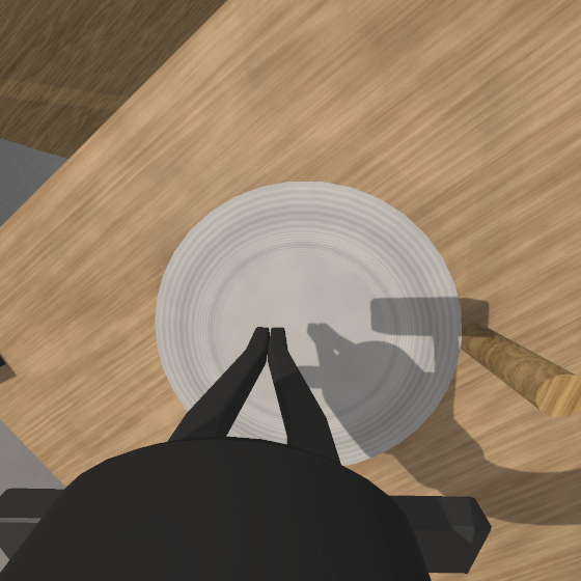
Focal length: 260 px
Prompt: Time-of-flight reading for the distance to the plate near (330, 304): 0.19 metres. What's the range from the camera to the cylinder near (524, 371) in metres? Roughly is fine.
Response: 0.13 metres.

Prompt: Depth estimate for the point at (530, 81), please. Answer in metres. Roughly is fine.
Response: 0.15 metres.

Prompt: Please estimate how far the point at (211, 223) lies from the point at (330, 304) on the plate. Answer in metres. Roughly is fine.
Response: 0.1 metres.

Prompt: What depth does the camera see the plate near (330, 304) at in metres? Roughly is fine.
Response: 0.19 metres.

